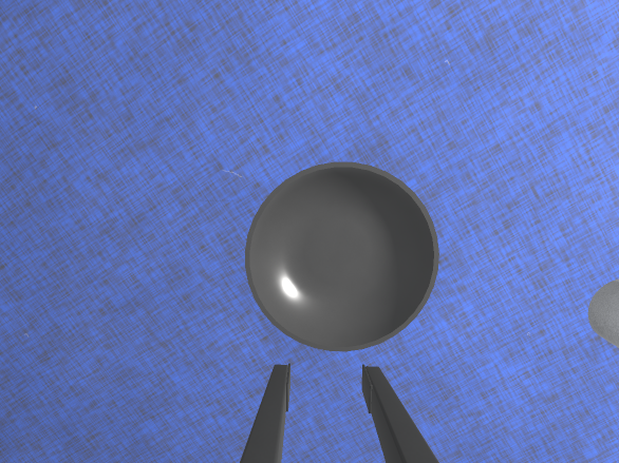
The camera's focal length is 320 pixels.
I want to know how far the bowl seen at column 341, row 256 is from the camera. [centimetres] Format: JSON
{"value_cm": 22}
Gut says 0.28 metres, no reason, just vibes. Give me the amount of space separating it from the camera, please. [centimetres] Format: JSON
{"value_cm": 22}
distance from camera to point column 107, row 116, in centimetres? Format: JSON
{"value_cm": 21.3}
